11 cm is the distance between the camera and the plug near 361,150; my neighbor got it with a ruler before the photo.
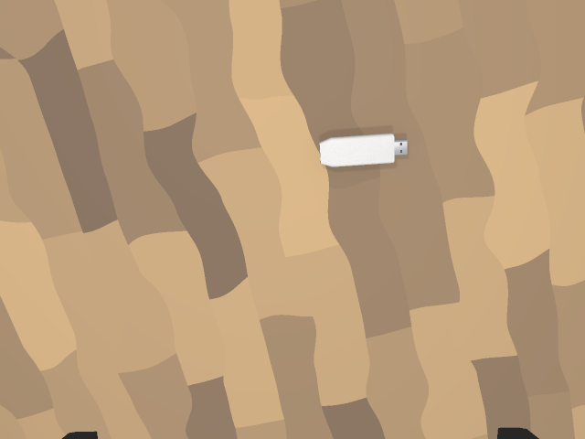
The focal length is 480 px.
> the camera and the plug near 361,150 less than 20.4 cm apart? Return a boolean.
True
